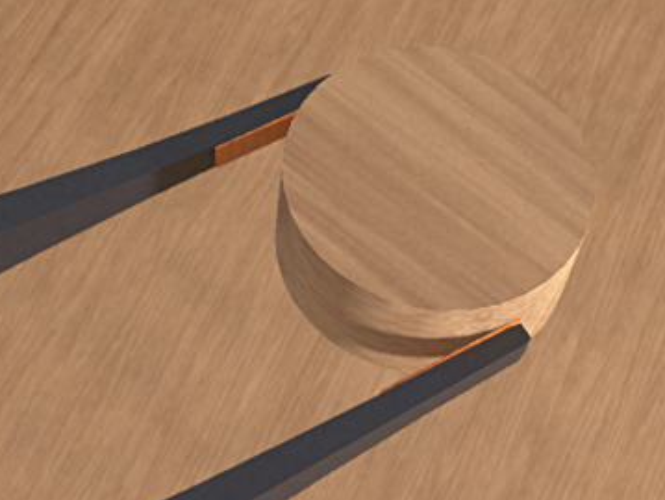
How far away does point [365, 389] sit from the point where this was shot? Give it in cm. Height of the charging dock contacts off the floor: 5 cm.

135 cm

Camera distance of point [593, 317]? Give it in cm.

137 cm

